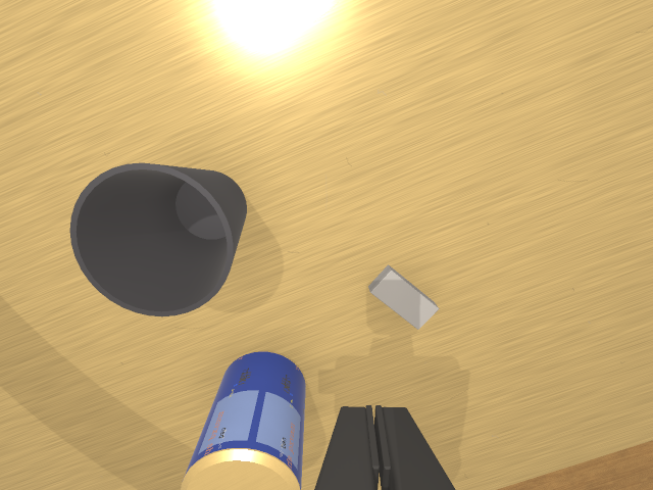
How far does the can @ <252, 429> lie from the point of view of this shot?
It's about 228mm away.

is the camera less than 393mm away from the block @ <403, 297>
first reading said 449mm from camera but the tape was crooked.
Yes

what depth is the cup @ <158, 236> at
That's 245mm.

